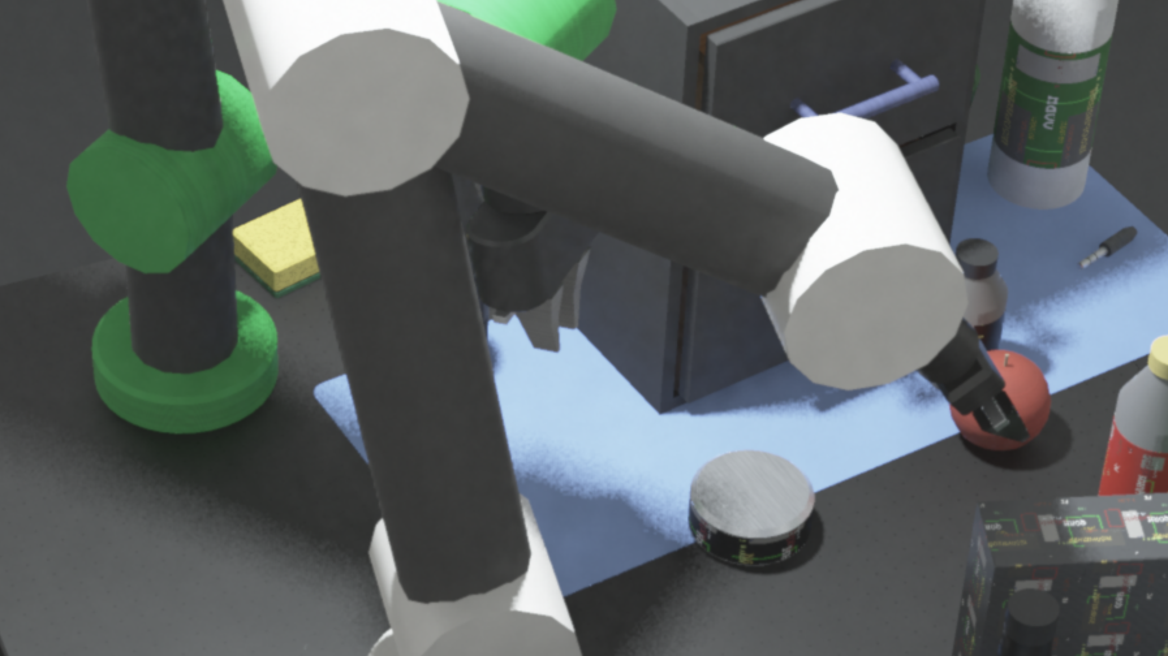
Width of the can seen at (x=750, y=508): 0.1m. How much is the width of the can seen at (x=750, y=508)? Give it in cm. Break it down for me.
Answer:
Physical size ≈ 10.0 cm (from the question)
So the width is 10.0 cm.
